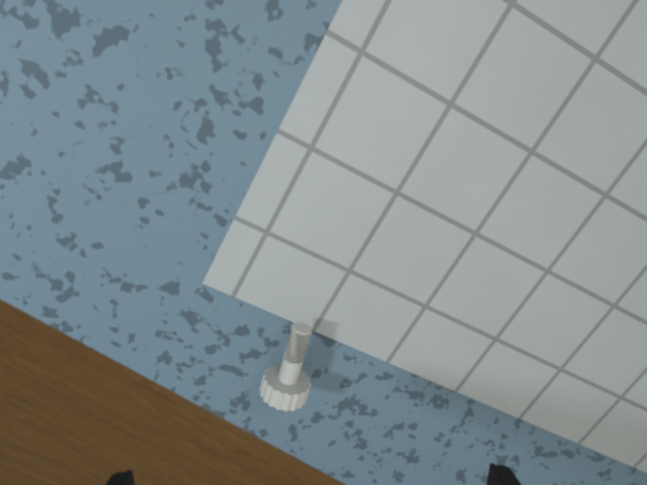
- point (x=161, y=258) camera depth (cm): 18.4
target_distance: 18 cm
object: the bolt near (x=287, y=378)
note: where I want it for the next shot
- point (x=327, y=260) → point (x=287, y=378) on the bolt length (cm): 4.8
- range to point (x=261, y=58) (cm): 15.9
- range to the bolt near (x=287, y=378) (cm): 19
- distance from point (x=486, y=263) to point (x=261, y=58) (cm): 11.2
